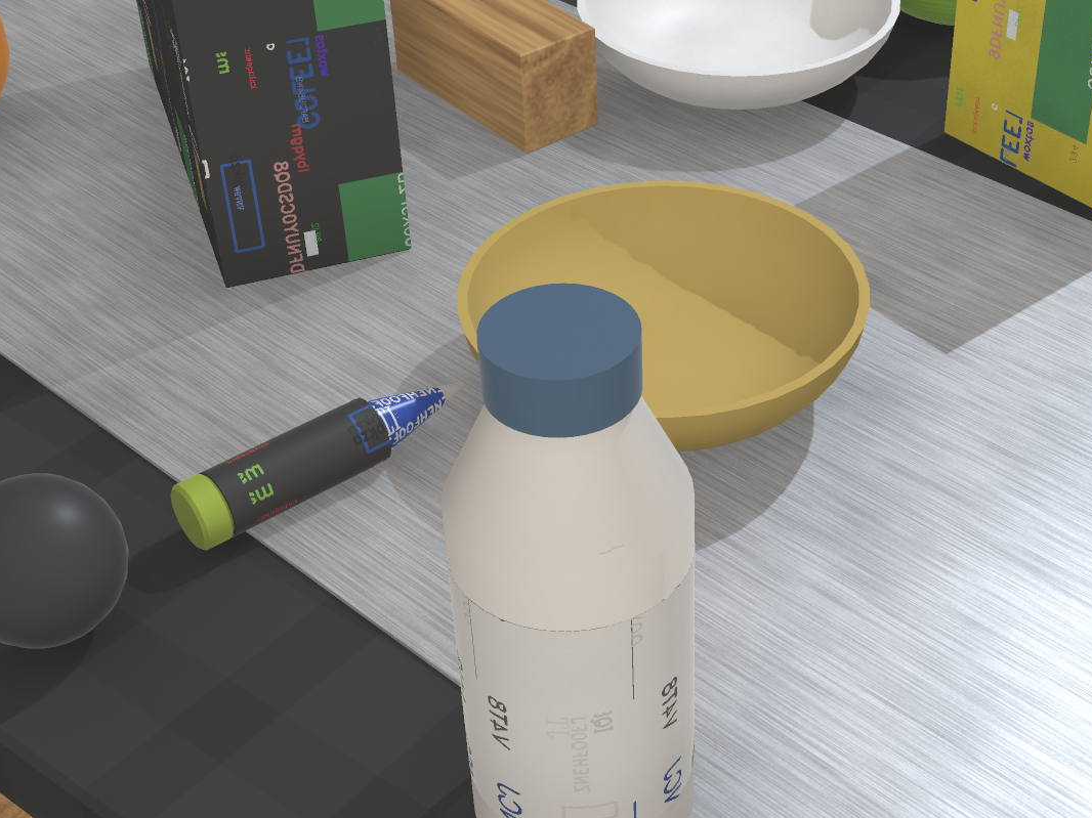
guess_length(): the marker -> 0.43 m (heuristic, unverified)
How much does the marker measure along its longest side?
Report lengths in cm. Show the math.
Depth ~ 49.9 cm
Edges: (179, 523), (460, 382)
Size in the image = sqrt((460 - 179)**2 + (523 - 382)**2) = 314 px
Focal length ~ 1860 px
Physical size = depth * size in the image / focal length = 49.9 * 314 / 1860 = 8.4 cm
